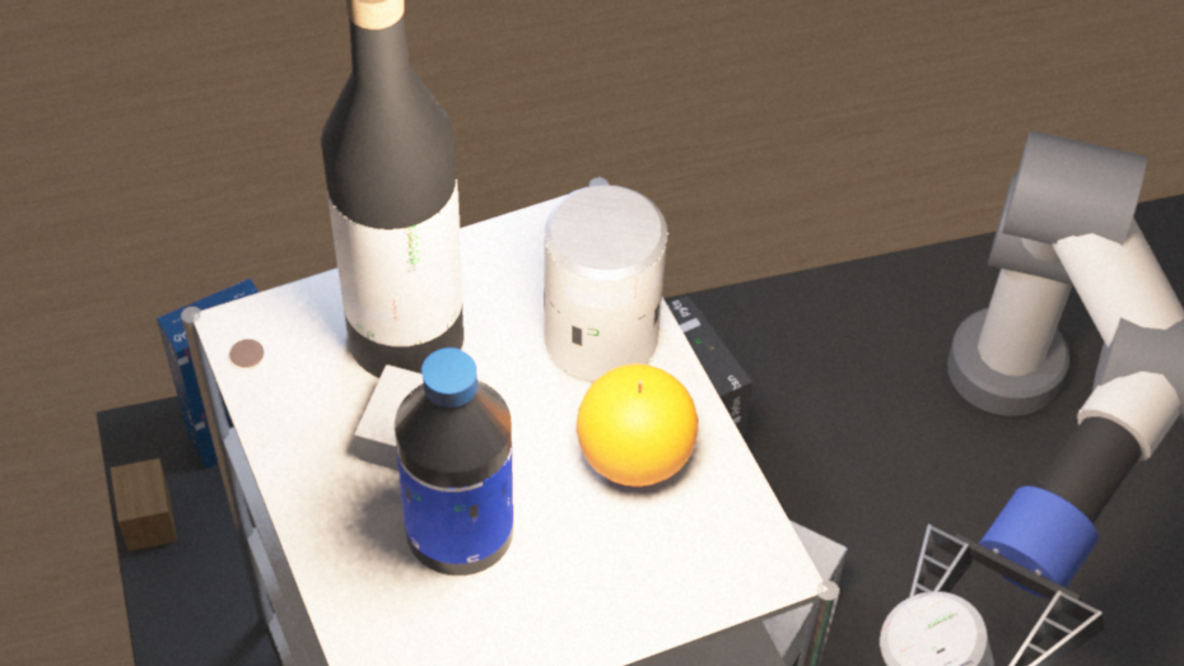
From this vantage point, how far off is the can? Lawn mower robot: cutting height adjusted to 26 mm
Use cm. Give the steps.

Real size ≈ 11.6 cm
Edge pixels: (605, 186), (605, 372)
Size in the image = 372 - 186 = 186 px
Focal length ≈ 1940 px
Distance = focal length · real size / size in the image = 1940 · 11.6 / 186 = 121.0 cm
